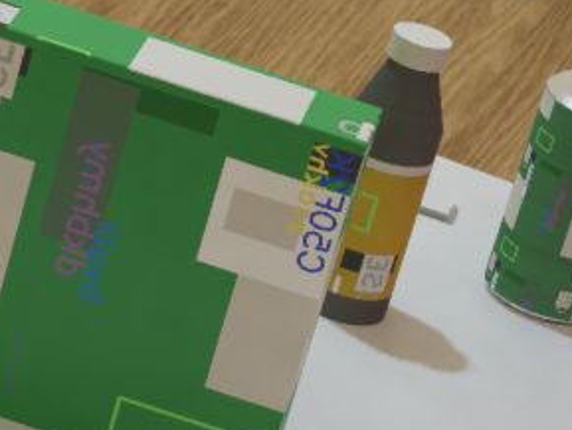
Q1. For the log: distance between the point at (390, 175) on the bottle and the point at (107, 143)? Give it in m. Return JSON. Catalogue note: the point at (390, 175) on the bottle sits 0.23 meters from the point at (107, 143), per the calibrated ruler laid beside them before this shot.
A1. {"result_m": 0.23}

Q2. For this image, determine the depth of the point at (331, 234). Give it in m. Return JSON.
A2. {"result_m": 1.46}

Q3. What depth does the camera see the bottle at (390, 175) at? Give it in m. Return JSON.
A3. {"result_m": 1.66}

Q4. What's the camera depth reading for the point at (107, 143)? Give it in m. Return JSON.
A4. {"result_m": 1.47}

